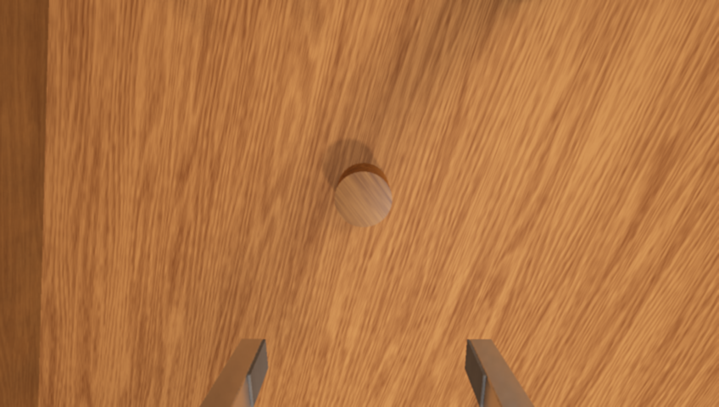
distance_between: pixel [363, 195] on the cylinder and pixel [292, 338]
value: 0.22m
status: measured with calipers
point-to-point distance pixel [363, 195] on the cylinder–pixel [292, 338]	0.22m.
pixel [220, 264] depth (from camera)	0.401m.
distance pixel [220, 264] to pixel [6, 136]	0.227m.
